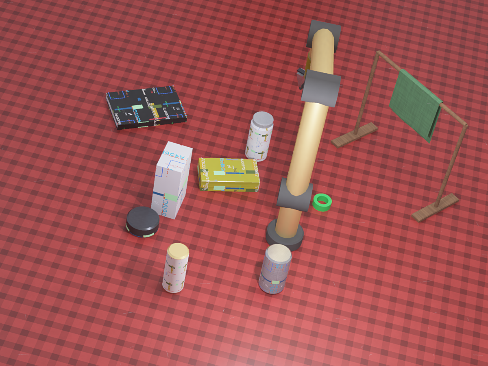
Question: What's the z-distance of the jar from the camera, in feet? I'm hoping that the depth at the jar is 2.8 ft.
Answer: 10.6 ft

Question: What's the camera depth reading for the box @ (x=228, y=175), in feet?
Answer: 10.5 ft

